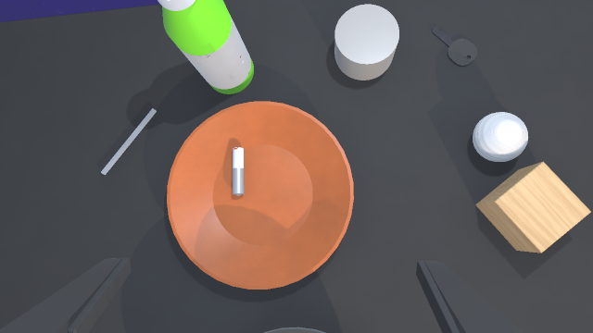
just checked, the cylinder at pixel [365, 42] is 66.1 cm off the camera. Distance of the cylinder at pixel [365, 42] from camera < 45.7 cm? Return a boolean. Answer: false
